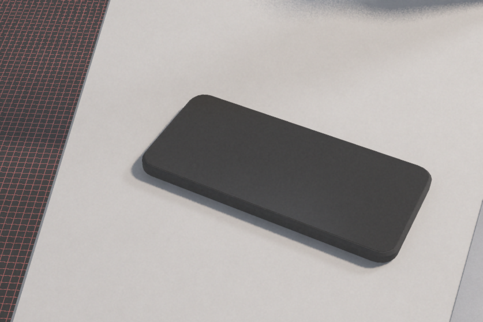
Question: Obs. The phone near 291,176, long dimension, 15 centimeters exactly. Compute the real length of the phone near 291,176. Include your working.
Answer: Real span ≈ 15.0 cm, as given
There's nothing to calculate: the length is 15.0 cm.
